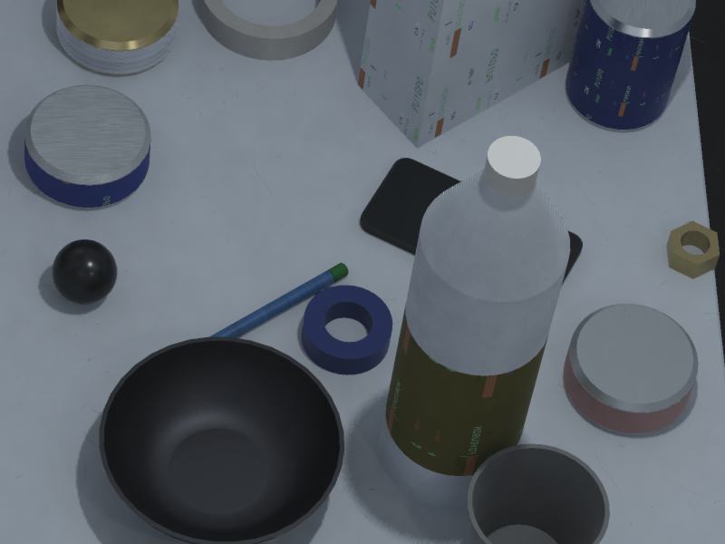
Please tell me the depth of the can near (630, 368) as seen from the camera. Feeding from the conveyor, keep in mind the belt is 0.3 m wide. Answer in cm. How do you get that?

True span ≈ 8.4 cm
Edge pixels: (568, 348), (692, 389)
Span in pixels = √((692 − 568)² + (389 − 348)²) = 131 px
Focal length ≈ 2840 px
Depth = focal length × true span ÷ span in pixels = 2840 × 8.4 ÷ 131 = 182.1 cm
